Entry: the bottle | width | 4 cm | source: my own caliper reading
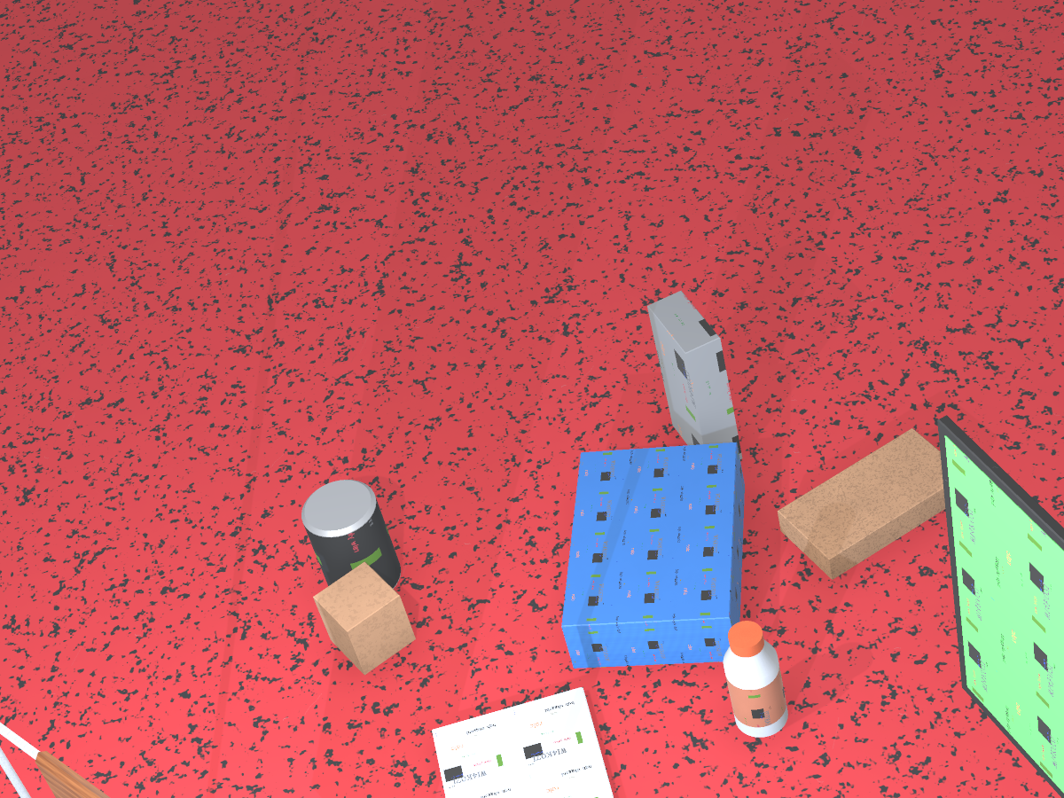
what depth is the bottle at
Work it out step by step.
Real size ≈ 4.0 cm (your figure)
Endpoints: (727, 684), (780, 673)
Size in the image = √((780 - 727)² + (684 - 673)²) = 54 px
Focal length ≈ 2140 px
Distance from the camera = focal length × real size / size in the image = 2140 × 4.0 / 54 = 158.5 cm
